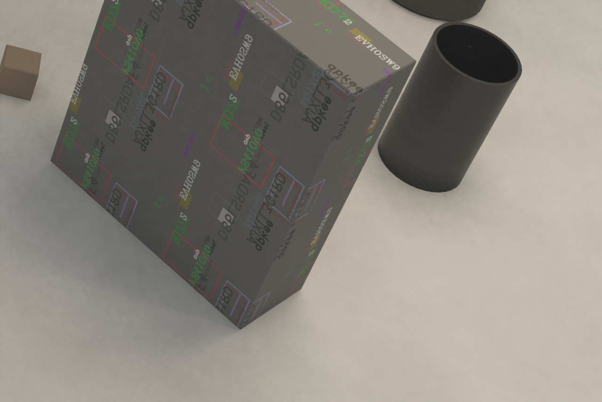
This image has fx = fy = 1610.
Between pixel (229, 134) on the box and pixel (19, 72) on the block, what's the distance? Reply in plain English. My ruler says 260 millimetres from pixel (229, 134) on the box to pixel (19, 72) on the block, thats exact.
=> It comes to 260 millimetres.
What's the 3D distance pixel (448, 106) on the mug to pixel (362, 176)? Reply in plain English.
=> It comes to 110 millimetres.
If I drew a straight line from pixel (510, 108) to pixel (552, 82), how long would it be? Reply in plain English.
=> Straight line: 91 millimetres.
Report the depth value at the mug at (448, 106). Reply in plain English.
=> The camera is 1474 millimetres from the mug at (448, 106).
